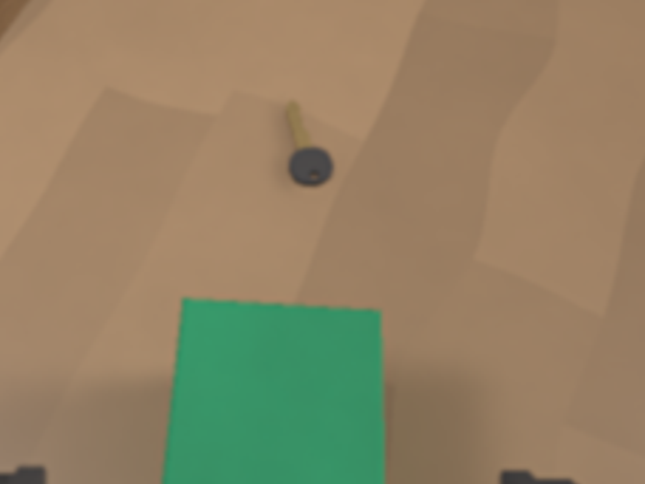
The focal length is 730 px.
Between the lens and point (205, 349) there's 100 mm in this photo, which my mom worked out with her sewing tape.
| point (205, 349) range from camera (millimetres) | 100 |
